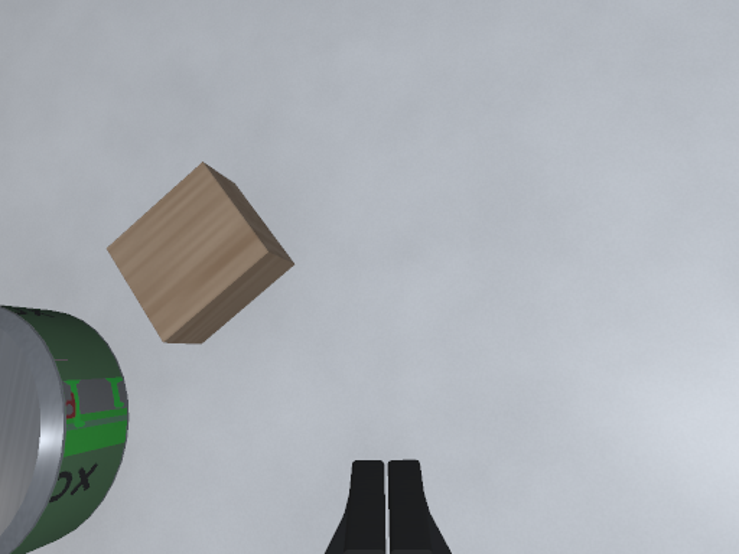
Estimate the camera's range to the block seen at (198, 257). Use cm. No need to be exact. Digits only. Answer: 15
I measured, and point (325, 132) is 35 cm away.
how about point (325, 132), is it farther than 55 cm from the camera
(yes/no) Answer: no
